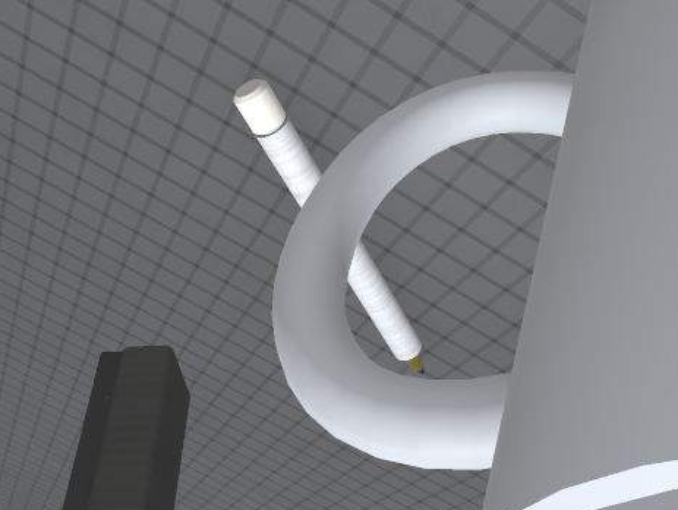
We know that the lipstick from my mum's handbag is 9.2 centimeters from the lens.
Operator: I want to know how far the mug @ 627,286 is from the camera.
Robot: It's roughly 5.8 centimeters from the lens.
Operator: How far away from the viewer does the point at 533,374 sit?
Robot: The point at 533,374 sits about 6.6 centimeters away.
